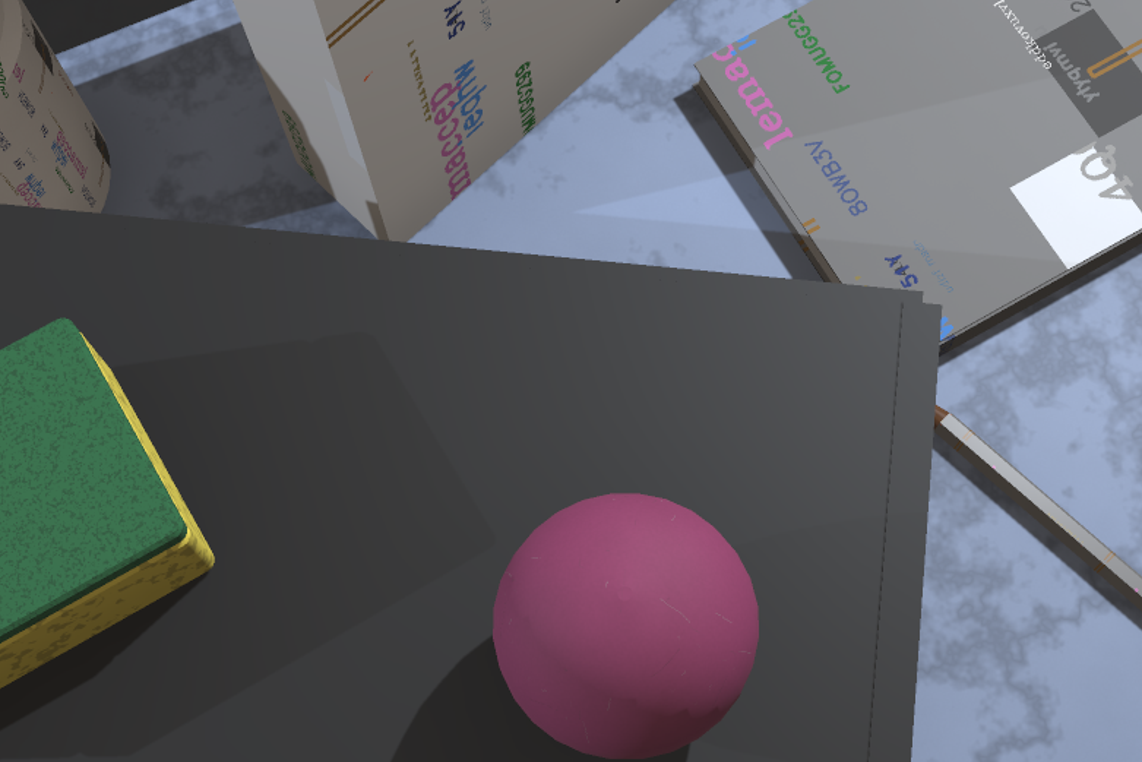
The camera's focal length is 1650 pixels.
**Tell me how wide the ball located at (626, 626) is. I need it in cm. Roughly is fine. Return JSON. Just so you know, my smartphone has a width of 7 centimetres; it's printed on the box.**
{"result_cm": 6}

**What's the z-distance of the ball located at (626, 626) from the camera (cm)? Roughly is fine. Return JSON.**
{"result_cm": 35}

